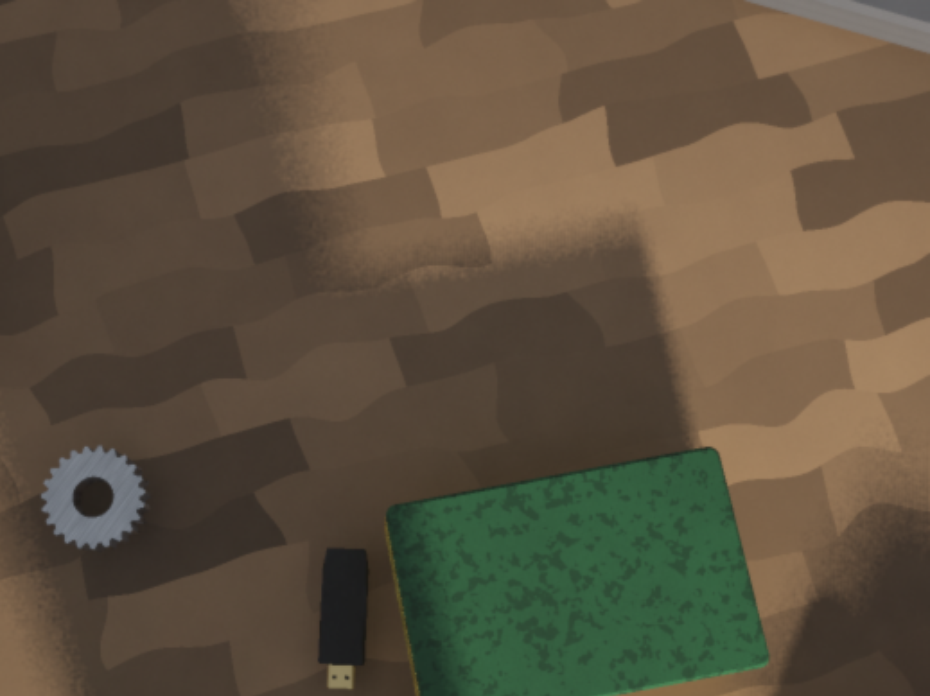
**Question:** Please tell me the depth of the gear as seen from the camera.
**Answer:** It's about 33.8 cm away.

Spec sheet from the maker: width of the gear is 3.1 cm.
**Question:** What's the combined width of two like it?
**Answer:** That comes to 6.2 cm.

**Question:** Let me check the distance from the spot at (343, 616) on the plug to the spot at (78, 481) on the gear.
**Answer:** It comes to 9.2 cm.

